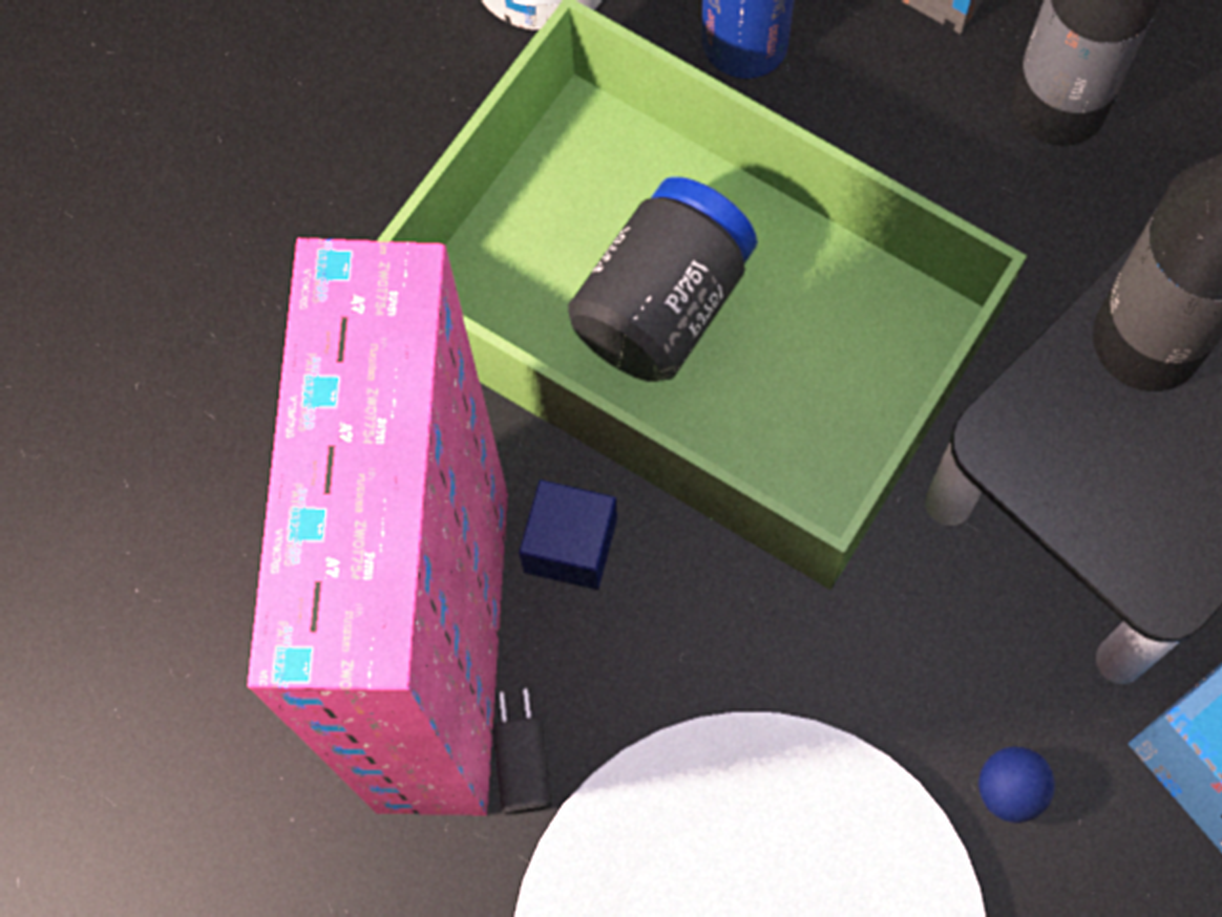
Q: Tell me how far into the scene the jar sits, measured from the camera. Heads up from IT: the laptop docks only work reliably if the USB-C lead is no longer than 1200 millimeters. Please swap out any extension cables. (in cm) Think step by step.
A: True size ≈ 11.2 cm
Opposite edges: (606, 362), (720, 195)
Size in the image = √((720 − 606)² + (362 − 195)²) = 202 px
Focal length ≈ 1810 px
Depth = focal length × true size ÷ size in the image = 1810 × 11.2 ÷ 202 = 100.4 cm
